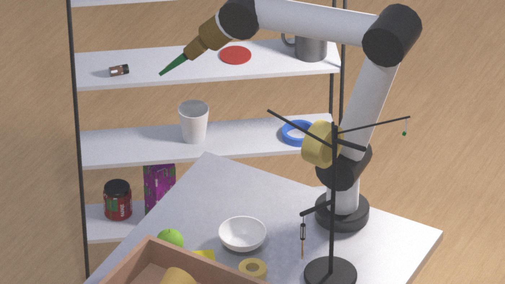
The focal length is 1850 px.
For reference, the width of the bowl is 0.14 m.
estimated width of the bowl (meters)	0.14
